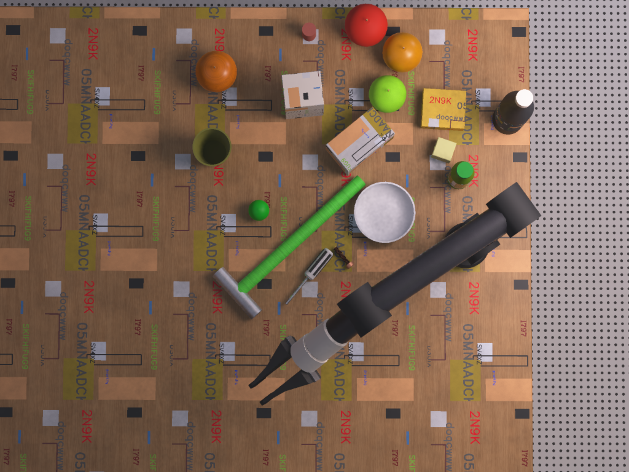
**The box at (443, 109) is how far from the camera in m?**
2.9 m

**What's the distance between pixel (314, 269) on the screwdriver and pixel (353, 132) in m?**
0.27 m

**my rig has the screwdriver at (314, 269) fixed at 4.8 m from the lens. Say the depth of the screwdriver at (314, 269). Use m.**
4.8 m

